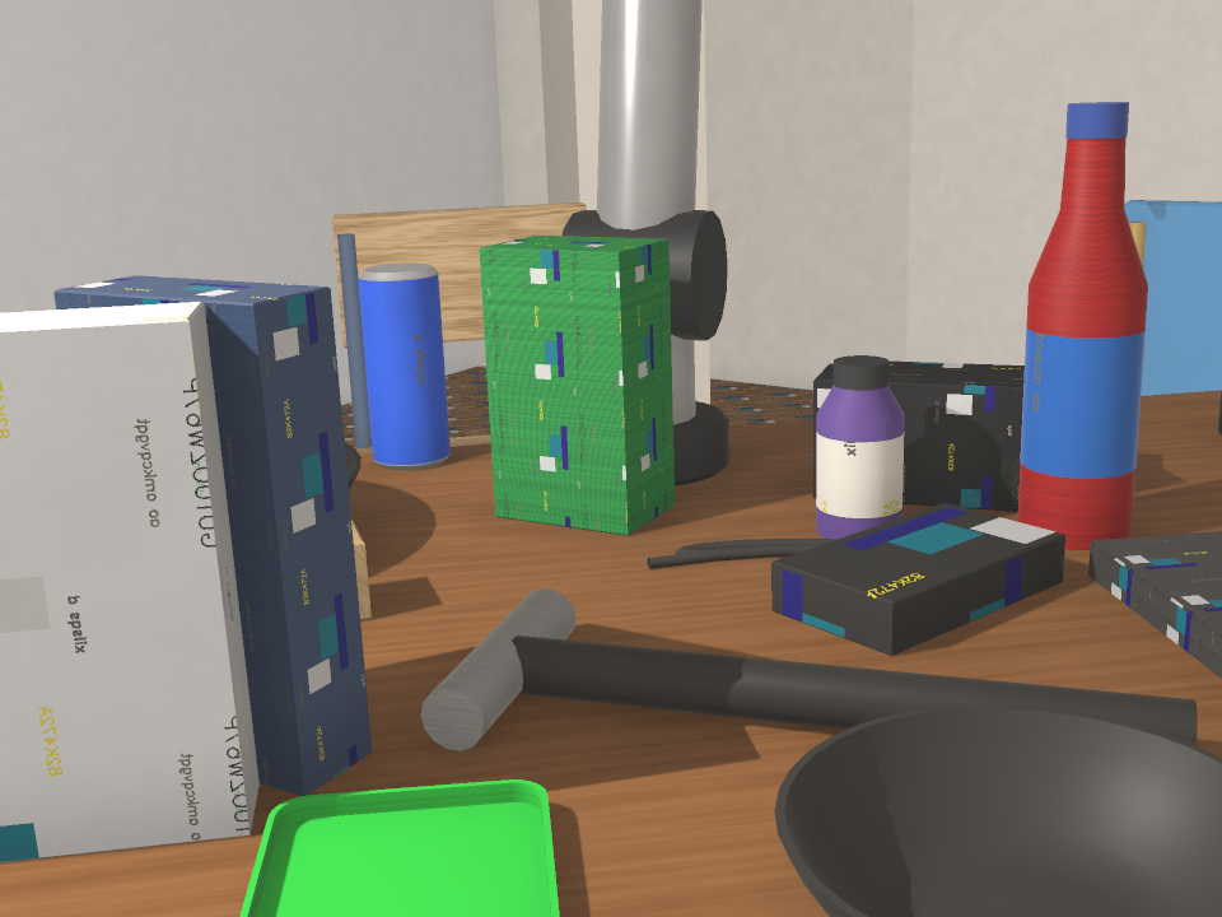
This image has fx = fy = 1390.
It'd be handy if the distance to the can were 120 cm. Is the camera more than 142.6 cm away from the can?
Nope
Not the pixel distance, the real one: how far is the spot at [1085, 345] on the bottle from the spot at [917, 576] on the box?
16.8 cm
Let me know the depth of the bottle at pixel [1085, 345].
71.4 cm
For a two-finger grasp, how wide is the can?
5.1 cm
